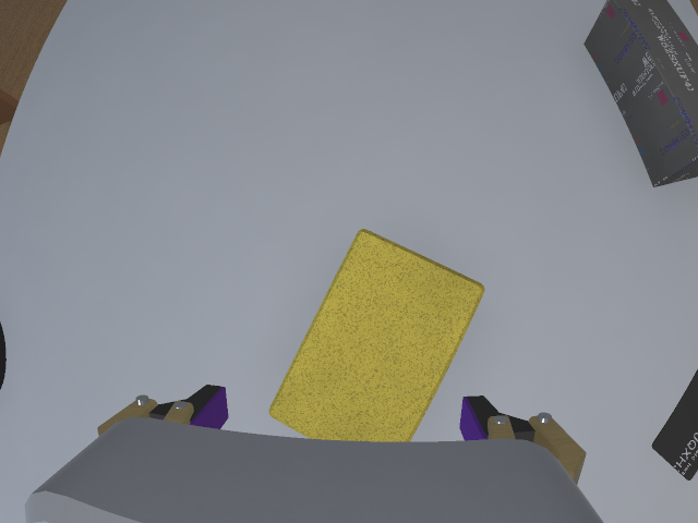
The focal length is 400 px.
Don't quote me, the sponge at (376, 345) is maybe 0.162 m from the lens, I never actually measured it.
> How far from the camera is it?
0.18 m.
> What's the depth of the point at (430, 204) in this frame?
0.227 m.
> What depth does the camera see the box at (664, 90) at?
0.165 m.
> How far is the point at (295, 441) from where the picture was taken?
0.069 m.
